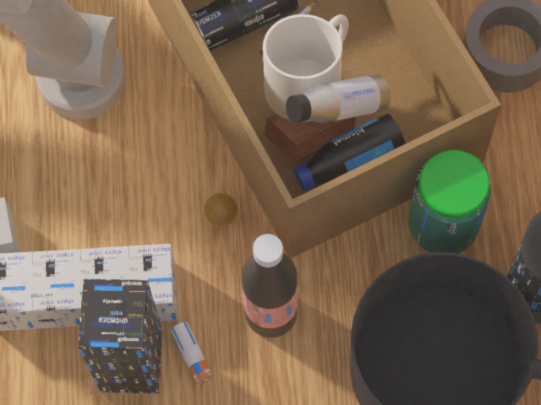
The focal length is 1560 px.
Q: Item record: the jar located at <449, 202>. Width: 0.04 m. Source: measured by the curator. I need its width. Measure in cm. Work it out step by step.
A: Actual span: about 4.0 cm (your figure)
No estimate is needed, so the answer is 4.0 cm.
